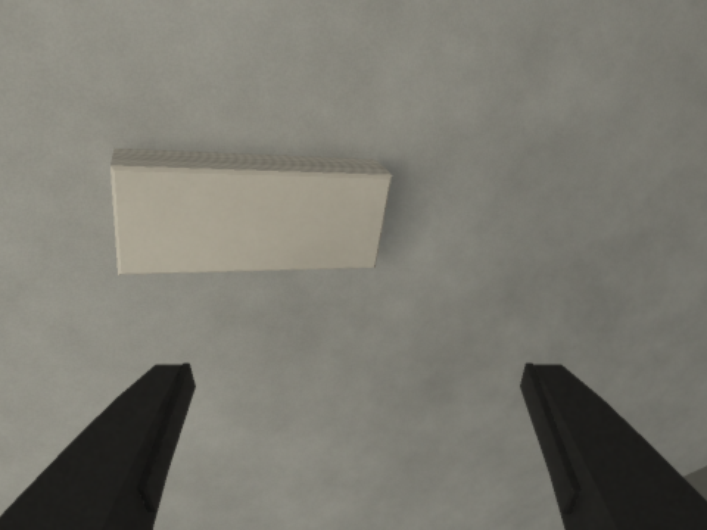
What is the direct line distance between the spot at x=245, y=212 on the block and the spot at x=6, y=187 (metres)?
0.082
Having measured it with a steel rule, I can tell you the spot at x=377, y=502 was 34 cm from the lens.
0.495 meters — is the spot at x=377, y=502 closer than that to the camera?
Yes.
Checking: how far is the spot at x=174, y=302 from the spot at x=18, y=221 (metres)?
0.066
